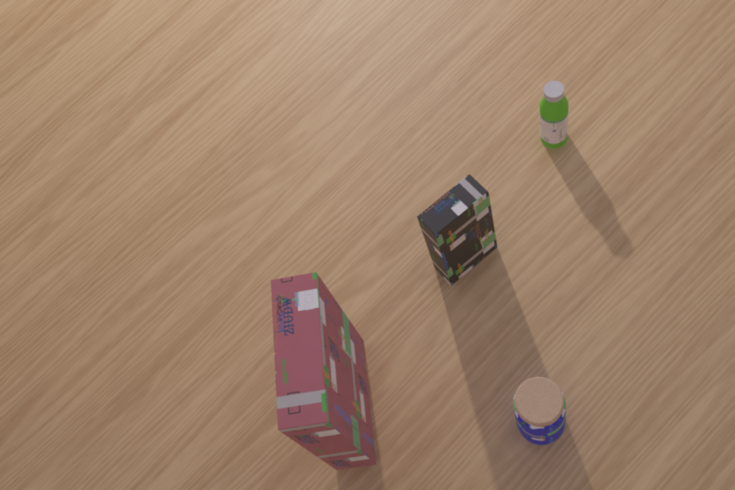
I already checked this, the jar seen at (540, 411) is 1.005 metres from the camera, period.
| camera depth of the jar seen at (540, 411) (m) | 1.005 |
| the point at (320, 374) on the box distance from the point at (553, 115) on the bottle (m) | 0.564 |
